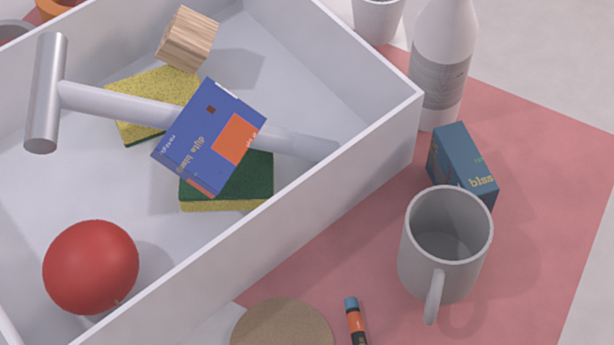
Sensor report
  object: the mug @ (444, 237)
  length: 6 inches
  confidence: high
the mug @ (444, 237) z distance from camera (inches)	40
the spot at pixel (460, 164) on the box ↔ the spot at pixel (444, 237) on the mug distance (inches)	4
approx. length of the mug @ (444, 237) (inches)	6
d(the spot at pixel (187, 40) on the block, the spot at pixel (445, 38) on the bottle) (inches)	13
